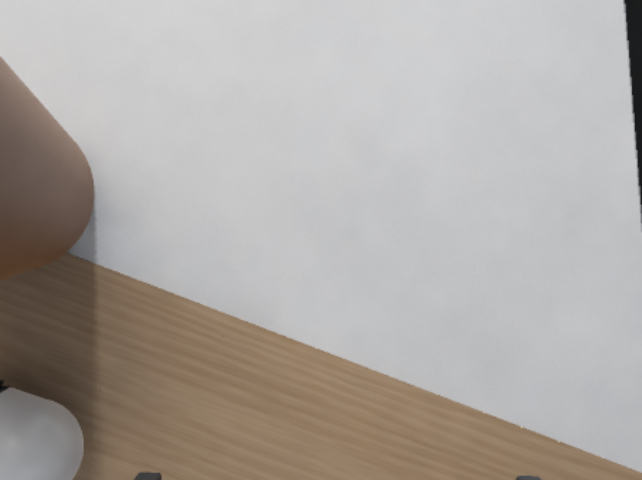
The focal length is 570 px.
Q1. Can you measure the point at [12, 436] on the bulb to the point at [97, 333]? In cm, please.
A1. 4.7 centimeters.

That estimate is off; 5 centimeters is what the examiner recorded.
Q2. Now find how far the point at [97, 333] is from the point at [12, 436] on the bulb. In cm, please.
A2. 5 centimeters.

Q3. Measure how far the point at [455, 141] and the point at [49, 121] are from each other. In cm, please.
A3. 15.7 centimeters.

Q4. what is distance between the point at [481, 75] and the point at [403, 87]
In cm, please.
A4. 3.4 centimeters.

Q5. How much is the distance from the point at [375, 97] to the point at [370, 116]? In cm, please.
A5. 0.8 centimeters.

